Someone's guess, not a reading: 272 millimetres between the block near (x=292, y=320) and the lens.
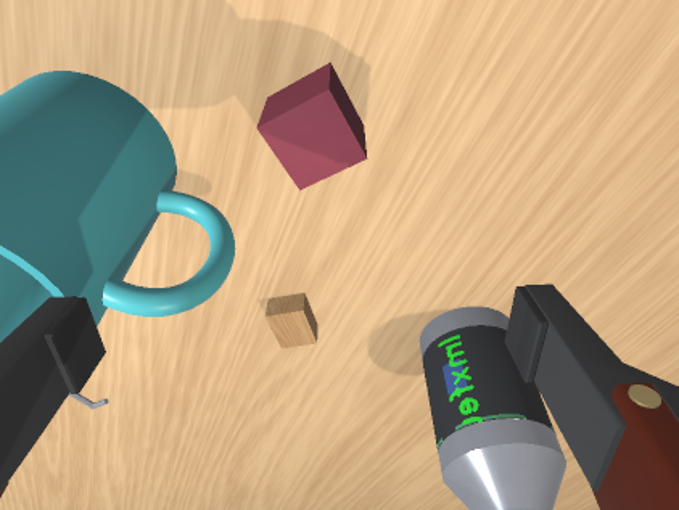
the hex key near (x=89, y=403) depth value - 334 millimetres.
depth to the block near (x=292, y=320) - 255 millimetres.
